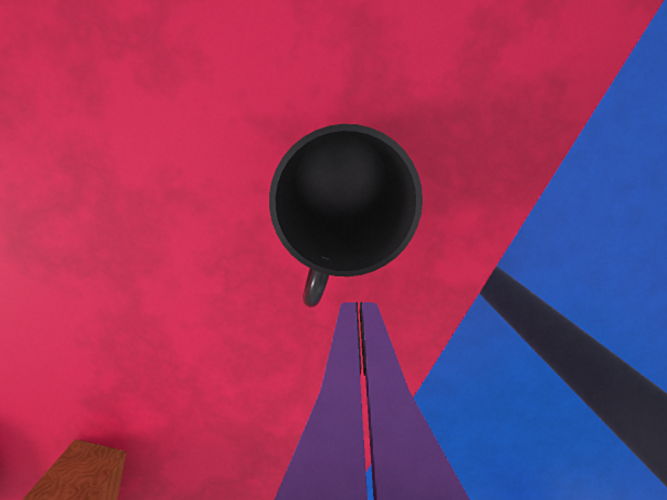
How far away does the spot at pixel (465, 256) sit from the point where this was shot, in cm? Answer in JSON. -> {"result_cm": 28.5}
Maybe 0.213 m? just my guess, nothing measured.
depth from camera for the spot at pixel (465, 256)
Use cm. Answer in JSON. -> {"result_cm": 28.5}
